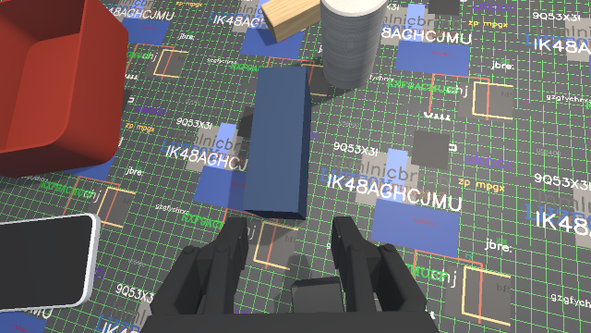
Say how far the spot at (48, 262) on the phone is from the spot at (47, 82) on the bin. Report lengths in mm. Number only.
196
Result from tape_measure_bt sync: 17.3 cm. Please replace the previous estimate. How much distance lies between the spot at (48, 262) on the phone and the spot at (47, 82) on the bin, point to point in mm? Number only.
173
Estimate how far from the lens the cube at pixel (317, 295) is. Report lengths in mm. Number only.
149
